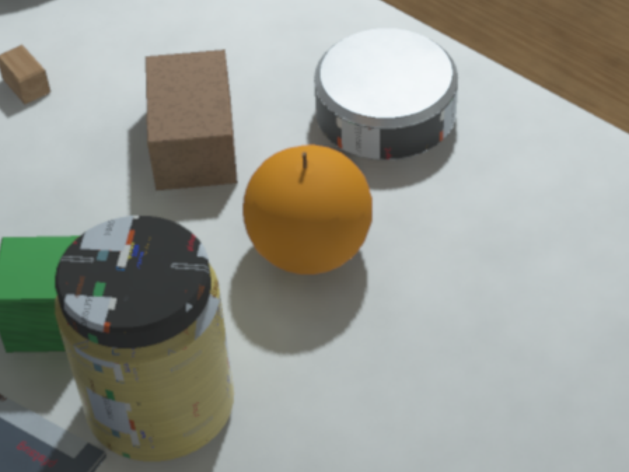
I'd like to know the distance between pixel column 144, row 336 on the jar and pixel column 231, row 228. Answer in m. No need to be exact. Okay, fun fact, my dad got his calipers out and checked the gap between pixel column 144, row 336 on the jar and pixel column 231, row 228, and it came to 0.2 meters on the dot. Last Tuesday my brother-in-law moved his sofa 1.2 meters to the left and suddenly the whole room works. 0.2 meters
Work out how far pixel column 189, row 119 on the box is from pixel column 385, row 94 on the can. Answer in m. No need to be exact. roughly 0.12 meters
